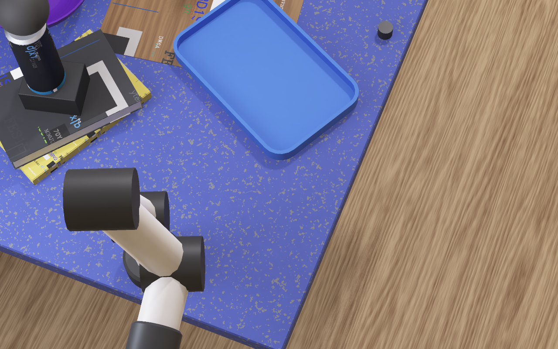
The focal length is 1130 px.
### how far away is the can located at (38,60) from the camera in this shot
1.45 m

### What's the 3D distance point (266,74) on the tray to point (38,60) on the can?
0.34 m

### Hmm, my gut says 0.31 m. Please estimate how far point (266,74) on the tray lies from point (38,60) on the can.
0.34 m

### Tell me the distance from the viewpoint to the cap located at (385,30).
1.63 m

